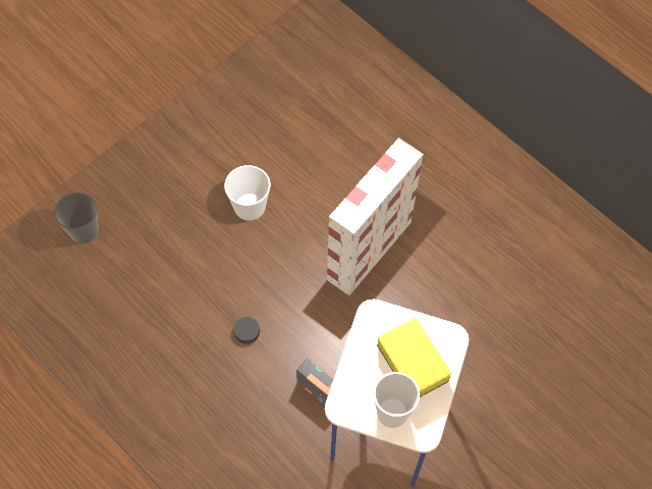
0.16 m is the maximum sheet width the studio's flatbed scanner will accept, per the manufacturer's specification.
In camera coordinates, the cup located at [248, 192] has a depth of 2.18 m.
